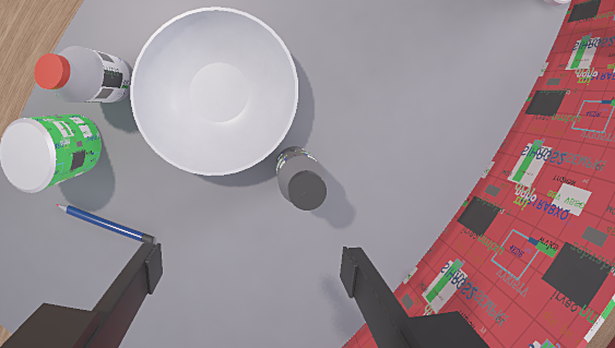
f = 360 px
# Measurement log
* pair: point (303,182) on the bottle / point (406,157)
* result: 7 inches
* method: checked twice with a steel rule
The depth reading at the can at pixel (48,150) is 10 inches.
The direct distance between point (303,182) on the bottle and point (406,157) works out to 7 inches.
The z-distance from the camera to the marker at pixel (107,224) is 14 inches.
